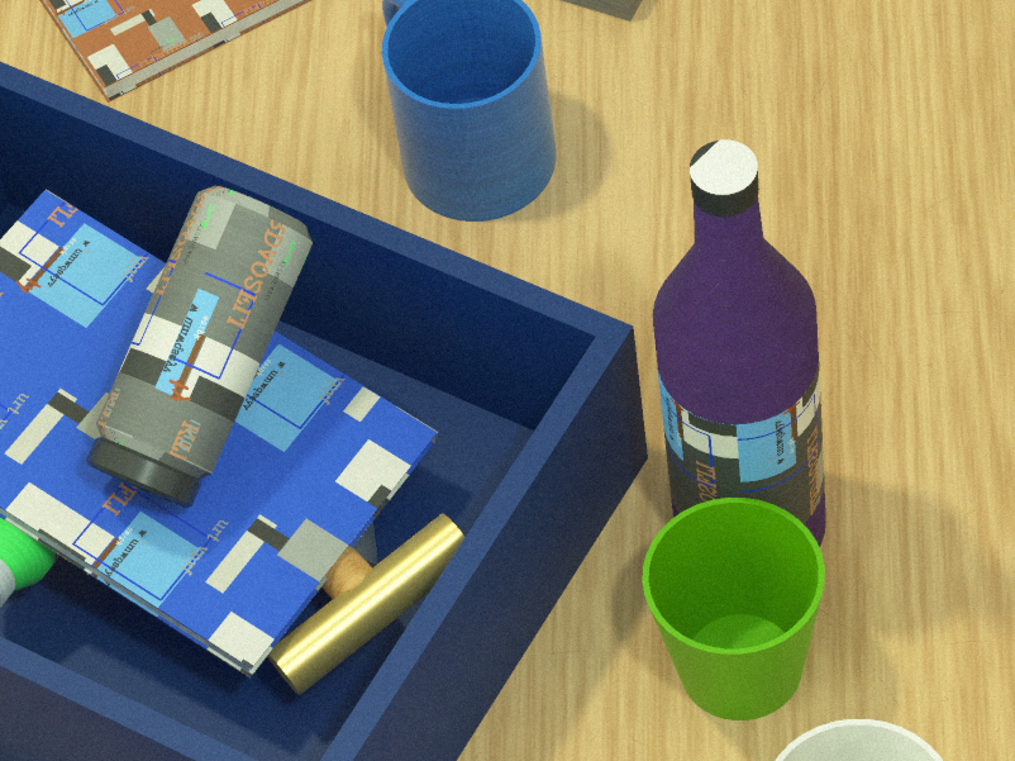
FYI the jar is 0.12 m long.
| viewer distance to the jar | 1.58 m. |
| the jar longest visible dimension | 0.12 m. |
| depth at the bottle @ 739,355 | 1.51 m. |
